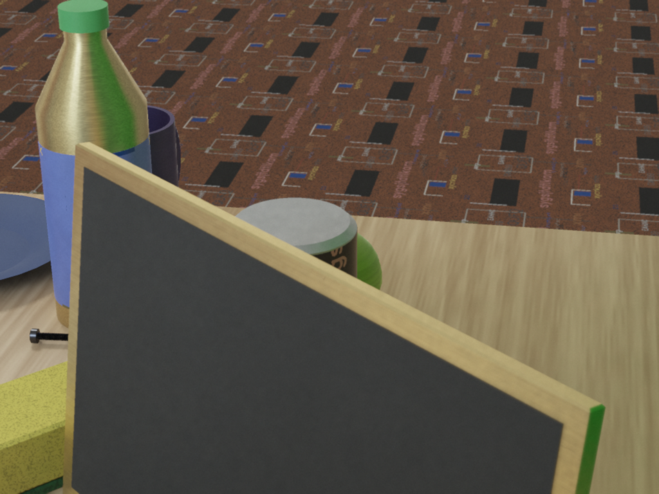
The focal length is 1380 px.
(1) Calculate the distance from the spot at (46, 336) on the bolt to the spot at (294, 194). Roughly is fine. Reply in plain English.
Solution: Close to 249 cm.
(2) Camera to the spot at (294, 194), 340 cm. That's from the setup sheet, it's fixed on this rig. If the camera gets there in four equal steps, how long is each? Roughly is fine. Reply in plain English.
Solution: That would be 85 cm.
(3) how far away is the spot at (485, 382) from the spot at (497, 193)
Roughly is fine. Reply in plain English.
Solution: I get 295 cm.
